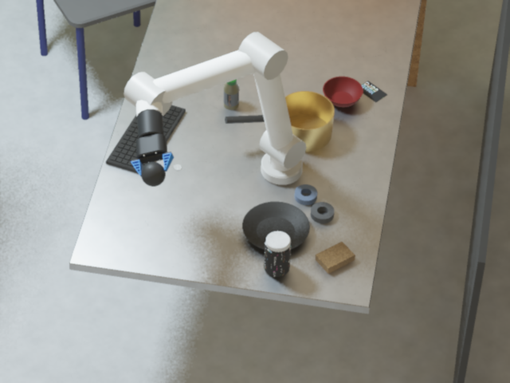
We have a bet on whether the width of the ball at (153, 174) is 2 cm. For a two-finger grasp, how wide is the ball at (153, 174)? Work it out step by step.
Depth ≈ 471.7 cm
Edges: (141, 174), (165, 174)
Span in pixels = 165 - 141 = 24 px
Focal length ≈ 1760 px
Real span = depth · span in pixels / focal length = 471.7 · 24 / 1760 = 6.4 cm
